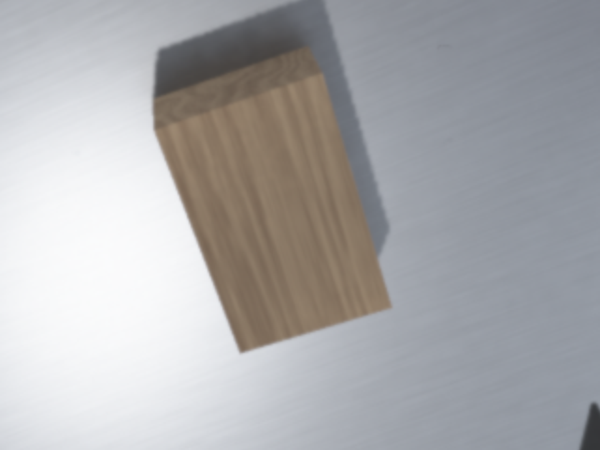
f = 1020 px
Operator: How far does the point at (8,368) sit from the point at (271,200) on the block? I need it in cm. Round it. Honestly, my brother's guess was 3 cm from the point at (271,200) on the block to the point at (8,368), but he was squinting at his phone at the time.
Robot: ~7 cm
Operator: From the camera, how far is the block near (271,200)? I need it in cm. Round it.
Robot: ~18 cm
